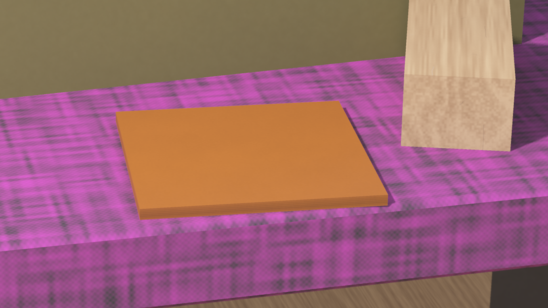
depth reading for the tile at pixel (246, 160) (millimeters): 672
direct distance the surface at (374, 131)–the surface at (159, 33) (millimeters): 94
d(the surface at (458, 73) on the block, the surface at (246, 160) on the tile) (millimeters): 82
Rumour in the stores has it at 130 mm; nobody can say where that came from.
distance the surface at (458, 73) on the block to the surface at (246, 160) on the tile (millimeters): 82
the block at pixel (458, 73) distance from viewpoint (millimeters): 685
